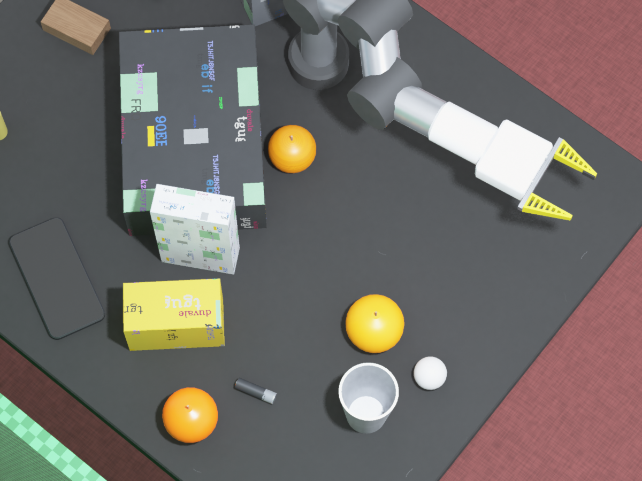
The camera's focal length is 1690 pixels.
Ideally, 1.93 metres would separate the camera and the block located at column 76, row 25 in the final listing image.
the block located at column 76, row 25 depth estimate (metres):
2.2
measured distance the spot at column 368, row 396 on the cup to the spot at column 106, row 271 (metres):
0.36
